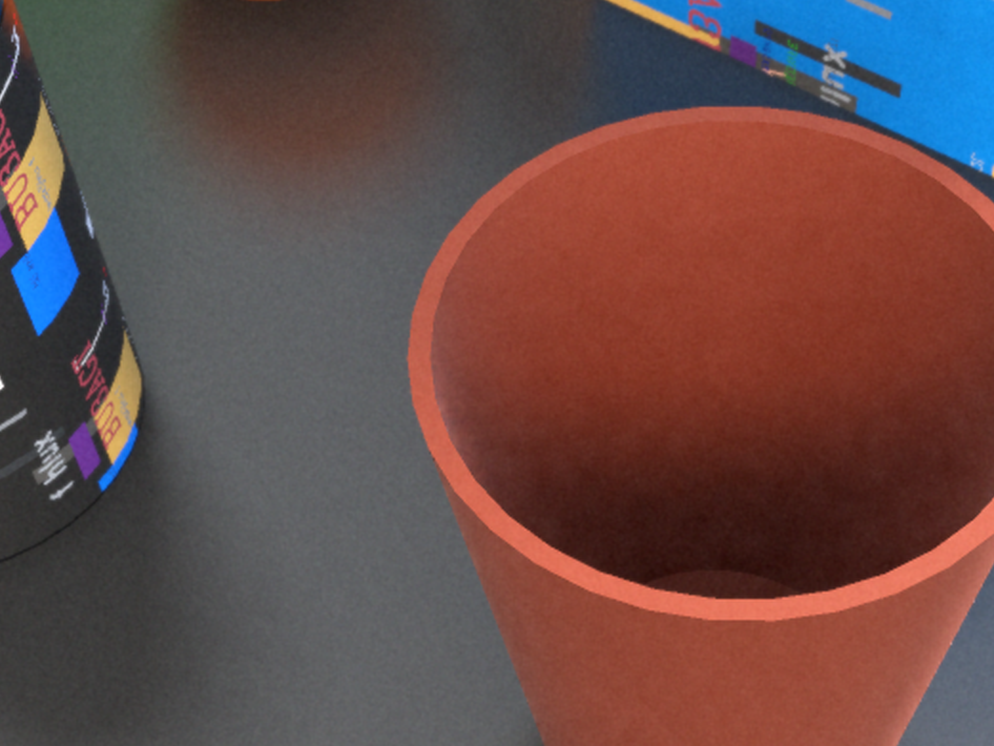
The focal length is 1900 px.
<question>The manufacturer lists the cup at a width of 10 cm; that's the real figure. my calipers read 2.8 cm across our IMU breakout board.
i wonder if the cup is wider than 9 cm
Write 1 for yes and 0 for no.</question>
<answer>1</answer>
